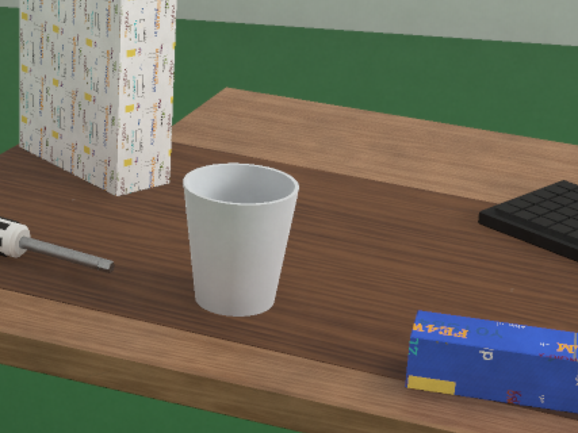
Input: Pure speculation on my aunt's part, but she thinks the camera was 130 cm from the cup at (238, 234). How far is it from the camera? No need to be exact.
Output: approximately 107 cm
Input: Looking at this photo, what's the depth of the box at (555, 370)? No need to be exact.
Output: approximately 99 cm
